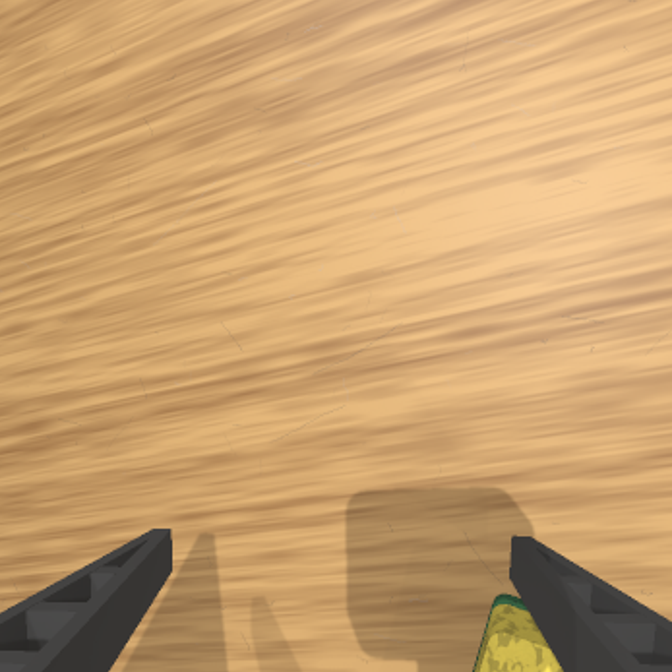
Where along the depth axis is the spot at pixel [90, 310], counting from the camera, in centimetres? approx. 19.2 cm
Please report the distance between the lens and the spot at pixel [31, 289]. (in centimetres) approx. 20 cm
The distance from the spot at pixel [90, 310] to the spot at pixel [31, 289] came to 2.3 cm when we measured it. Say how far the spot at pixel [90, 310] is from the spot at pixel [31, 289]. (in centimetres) 2.3 cm
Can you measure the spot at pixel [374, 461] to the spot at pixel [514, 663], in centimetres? approx. 5.7 cm
